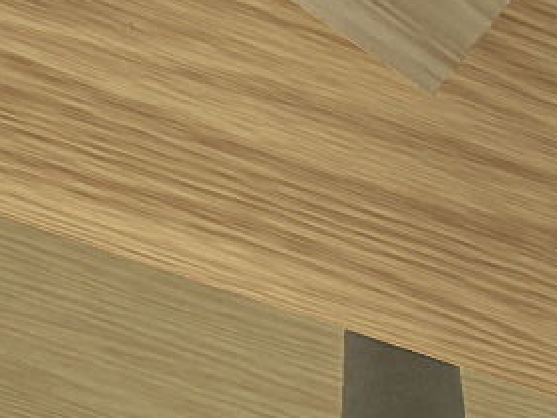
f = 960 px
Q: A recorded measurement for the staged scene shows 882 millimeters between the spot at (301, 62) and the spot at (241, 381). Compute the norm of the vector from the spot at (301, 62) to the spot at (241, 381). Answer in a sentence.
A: You said it's 882 millimeters.
